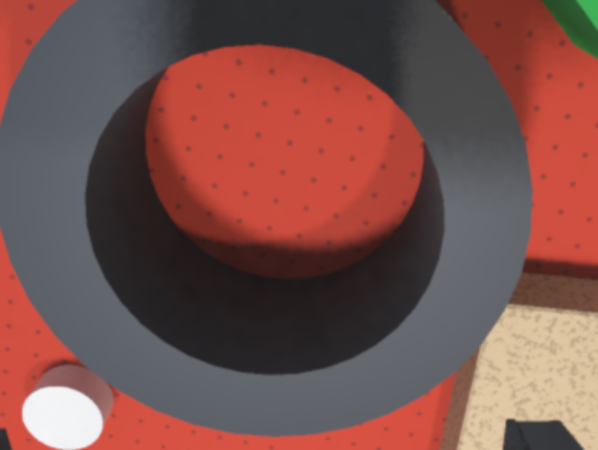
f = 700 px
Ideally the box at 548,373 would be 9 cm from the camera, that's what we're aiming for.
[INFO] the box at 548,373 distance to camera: 19.2 cm
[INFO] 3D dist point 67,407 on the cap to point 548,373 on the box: 14.4 cm
